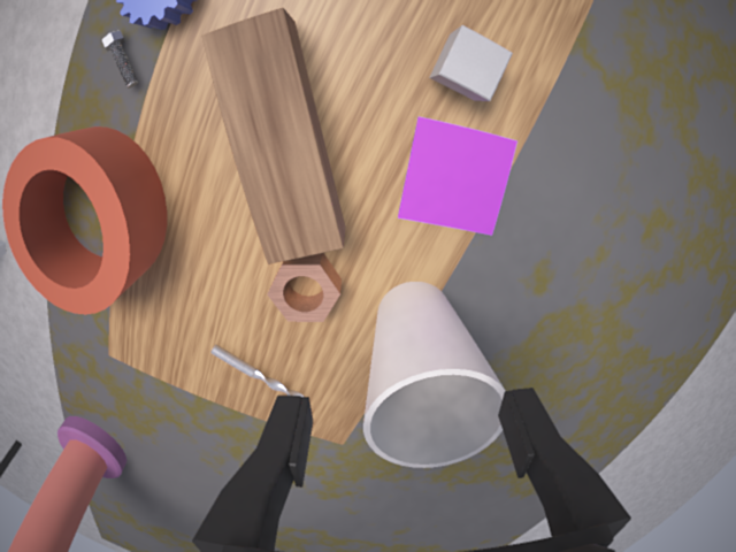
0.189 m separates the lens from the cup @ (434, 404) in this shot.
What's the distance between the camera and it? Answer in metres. Based on your figure, 0.189 m.
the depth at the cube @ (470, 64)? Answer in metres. 0.142 m.
